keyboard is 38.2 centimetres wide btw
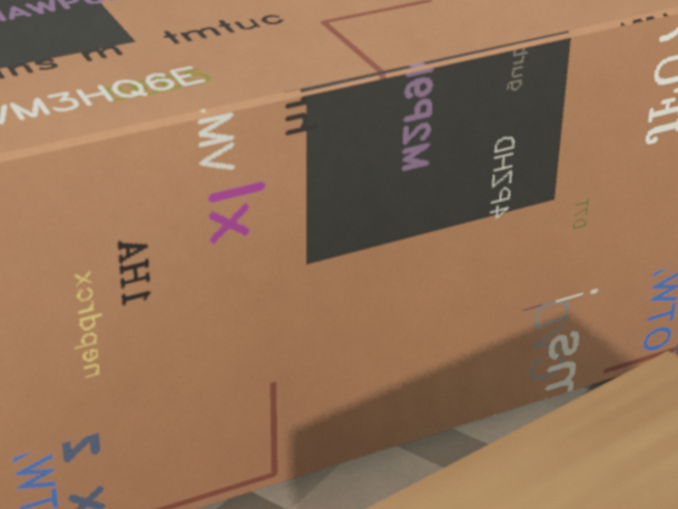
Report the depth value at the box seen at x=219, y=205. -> 22.3 centimetres
